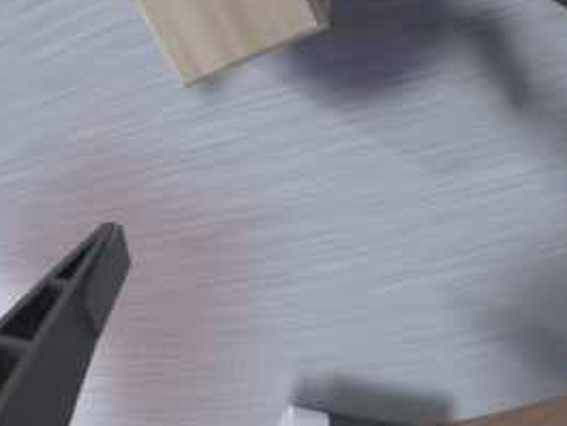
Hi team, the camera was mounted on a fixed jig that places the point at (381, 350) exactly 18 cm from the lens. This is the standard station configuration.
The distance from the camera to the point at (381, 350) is 18 cm.
